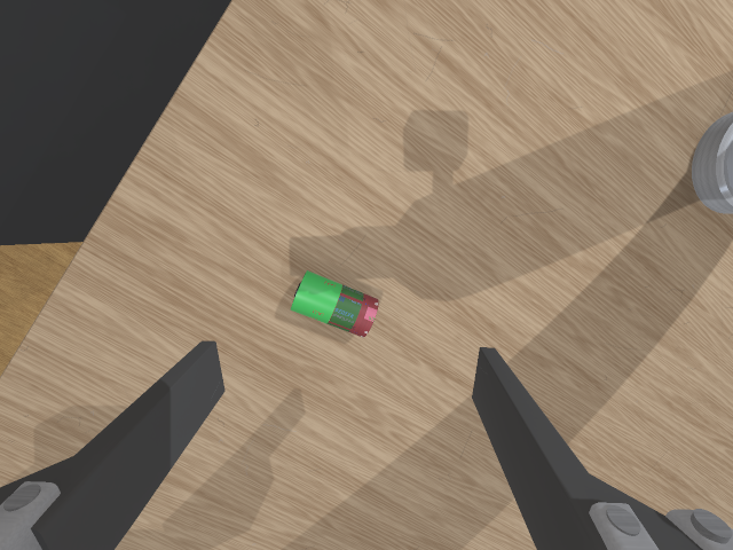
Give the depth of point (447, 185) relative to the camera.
About 9.6 inches
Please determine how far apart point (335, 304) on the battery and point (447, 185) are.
About 5.3 inches
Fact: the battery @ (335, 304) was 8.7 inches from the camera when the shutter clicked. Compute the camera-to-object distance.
8.7 inches
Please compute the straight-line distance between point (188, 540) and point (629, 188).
About 20.5 inches
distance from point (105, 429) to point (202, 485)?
About 10.3 inches
